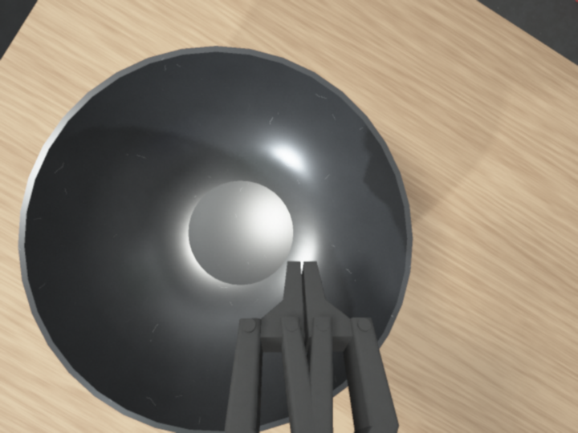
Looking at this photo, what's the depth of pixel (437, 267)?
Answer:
about 20.5 cm
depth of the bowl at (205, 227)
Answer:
about 19.5 cm
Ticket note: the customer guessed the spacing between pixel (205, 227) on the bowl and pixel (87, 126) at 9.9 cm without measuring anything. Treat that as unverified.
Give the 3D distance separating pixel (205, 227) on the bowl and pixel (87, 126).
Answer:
about 9.3 cm
